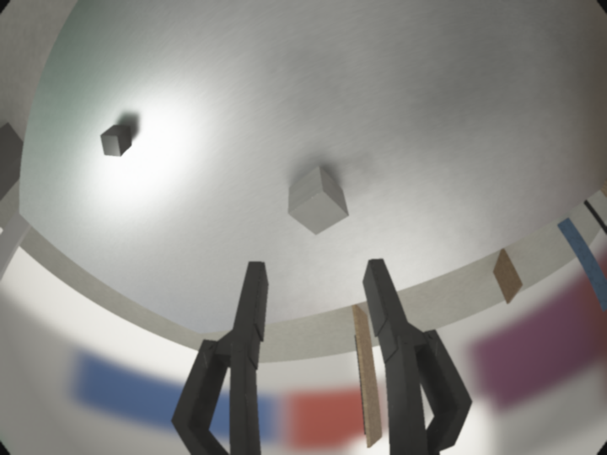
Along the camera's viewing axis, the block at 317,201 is 234 mm out.
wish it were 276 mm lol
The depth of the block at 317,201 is 234 mm.
